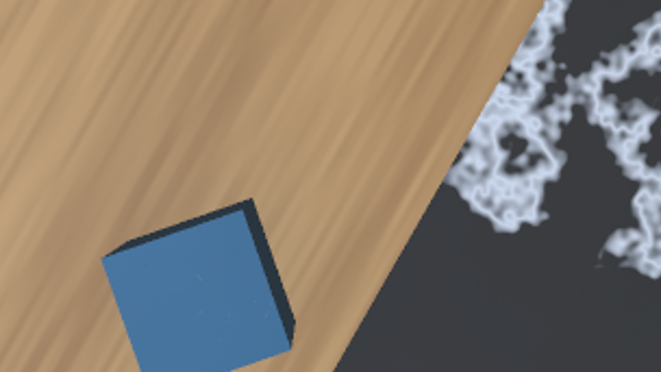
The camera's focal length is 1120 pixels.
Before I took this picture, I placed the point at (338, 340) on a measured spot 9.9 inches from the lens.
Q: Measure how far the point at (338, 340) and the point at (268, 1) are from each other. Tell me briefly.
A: Straight line: 3 inches.
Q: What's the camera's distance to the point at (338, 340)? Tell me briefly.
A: It's 9.9 inches.
